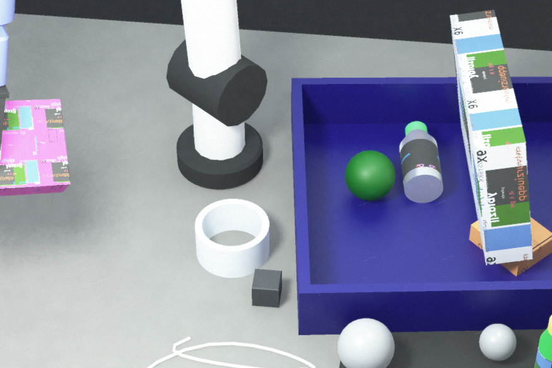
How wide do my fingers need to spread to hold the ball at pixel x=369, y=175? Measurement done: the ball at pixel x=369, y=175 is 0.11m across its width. 0.11m
